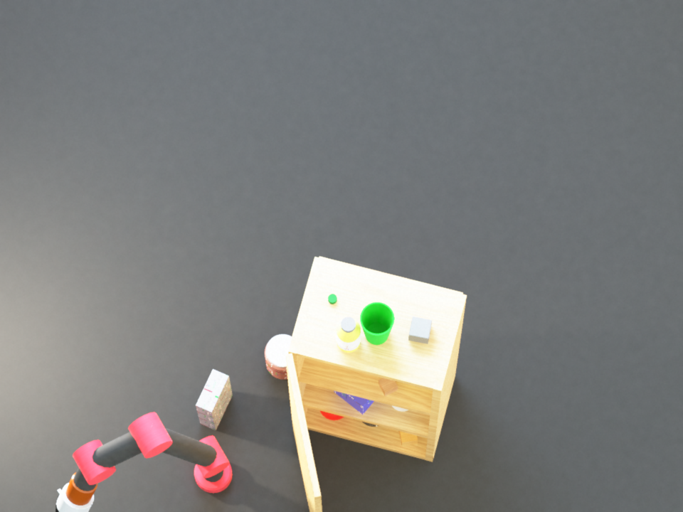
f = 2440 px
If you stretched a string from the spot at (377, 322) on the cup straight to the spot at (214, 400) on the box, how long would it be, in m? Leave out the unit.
0.59
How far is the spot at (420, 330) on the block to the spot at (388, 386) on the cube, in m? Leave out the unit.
0.23
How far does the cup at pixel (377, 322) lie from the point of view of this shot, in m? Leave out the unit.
5.01
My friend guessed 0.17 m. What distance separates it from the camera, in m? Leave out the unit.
5.01
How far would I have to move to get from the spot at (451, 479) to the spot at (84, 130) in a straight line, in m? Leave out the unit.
1.21
